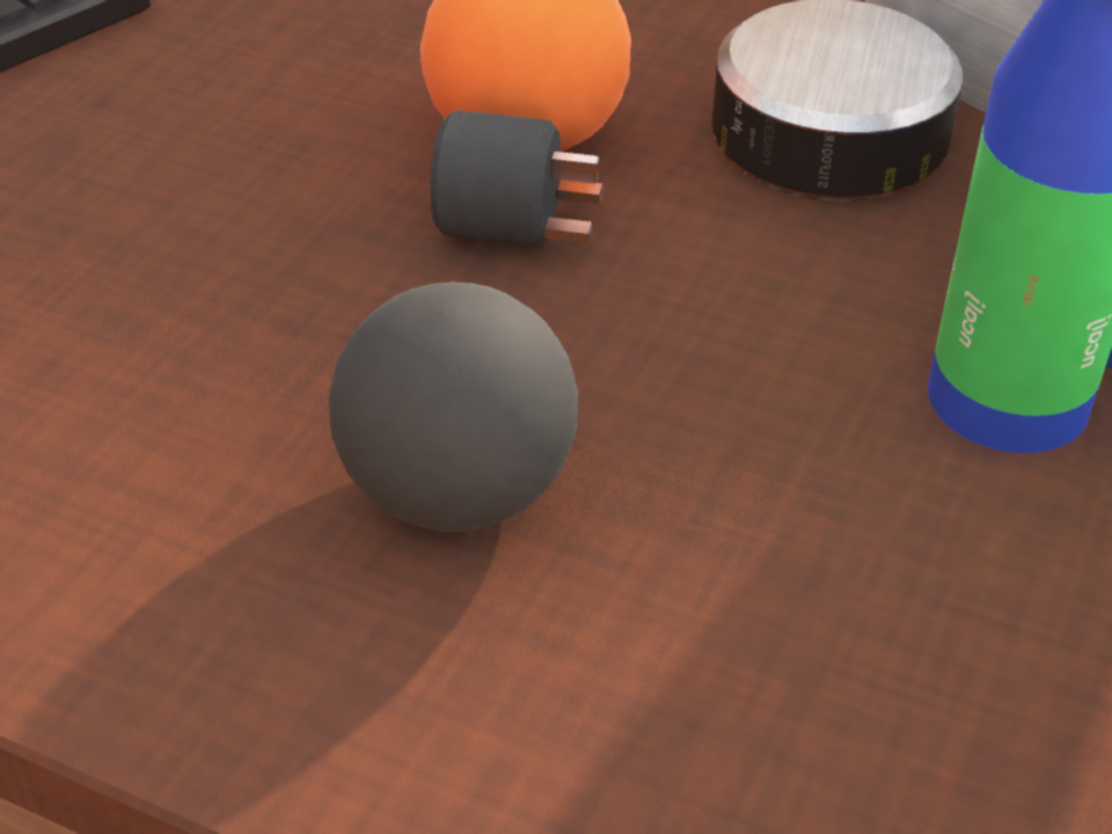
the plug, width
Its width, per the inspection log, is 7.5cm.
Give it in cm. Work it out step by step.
Actual size = 7.5 cm, as given
No estimate is needed, so the answer is 7.5 cm.
